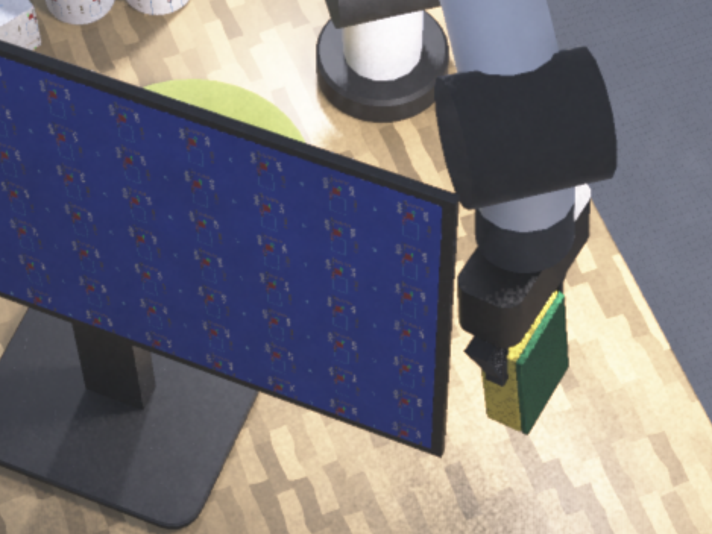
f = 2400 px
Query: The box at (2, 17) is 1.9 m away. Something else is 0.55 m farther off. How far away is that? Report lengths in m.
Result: 2.45 m
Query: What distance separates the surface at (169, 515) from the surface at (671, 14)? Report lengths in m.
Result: roughly 1.28 m
